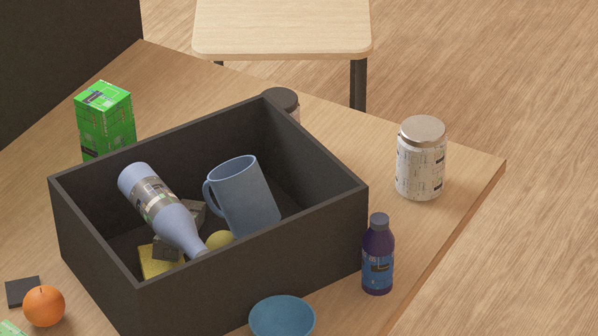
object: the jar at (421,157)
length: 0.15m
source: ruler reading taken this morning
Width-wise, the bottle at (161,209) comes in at 0.06m.
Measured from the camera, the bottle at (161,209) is 1.93m away.
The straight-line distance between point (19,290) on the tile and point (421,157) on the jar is 0.7m.
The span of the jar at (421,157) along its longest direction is 0.15m.
